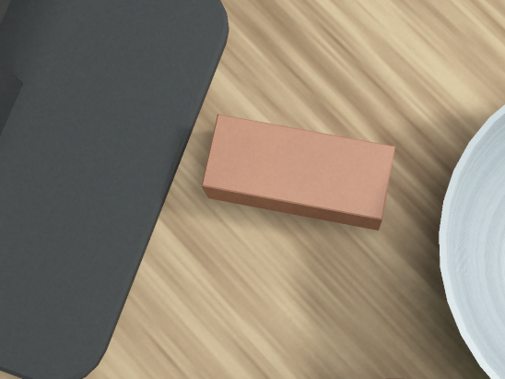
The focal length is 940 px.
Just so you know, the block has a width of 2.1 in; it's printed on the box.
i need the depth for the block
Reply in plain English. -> It's 22.4 in away.
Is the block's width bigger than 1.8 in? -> yes
